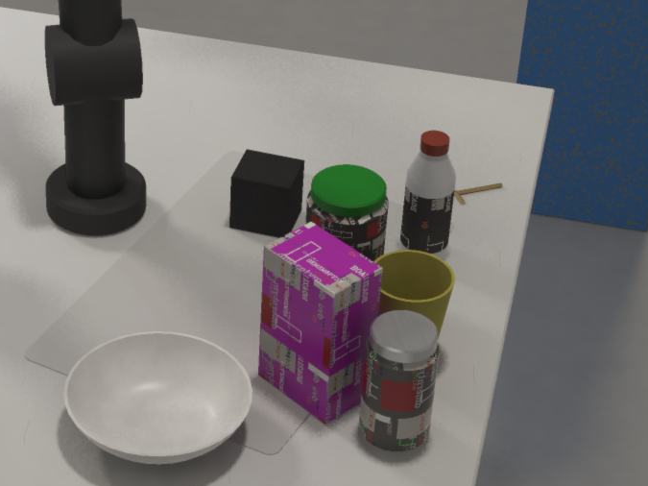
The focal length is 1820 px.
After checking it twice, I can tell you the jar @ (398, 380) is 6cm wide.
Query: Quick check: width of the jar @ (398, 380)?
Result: You said it's 6cm.
